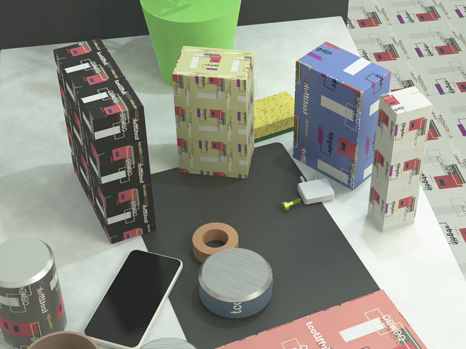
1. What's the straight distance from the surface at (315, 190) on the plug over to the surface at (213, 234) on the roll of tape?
0.151 m
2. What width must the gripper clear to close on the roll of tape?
0.058 m
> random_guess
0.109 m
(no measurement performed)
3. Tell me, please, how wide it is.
0.058 m
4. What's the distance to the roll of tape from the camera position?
1.138 m
